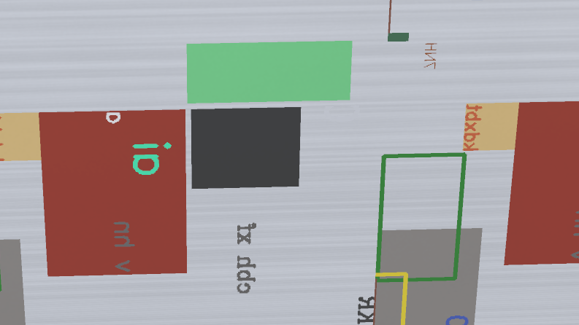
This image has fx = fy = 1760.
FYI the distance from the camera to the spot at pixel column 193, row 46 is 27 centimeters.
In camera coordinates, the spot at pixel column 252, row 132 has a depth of 27.8 centimeters.
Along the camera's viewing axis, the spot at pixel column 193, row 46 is 27 centimeters out.
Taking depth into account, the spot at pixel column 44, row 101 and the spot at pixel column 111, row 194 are 2 centimeters apart.
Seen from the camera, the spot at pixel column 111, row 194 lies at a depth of 28.2 centimeters.
